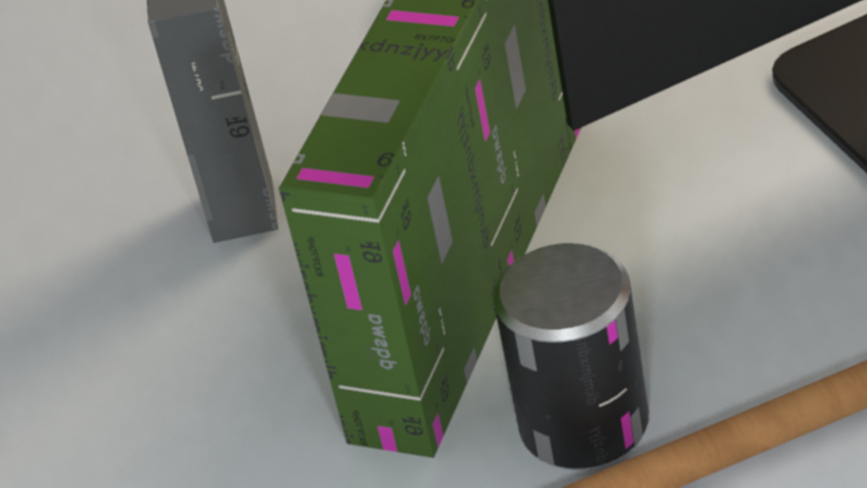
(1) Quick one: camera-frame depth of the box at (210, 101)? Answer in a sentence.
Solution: Measured from the camera, the box at (210, 101) is 141 cm away.
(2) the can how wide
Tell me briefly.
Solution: Width-wise, the can comes in at 7 cm.
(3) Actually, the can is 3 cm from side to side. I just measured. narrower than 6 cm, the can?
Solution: Yes.
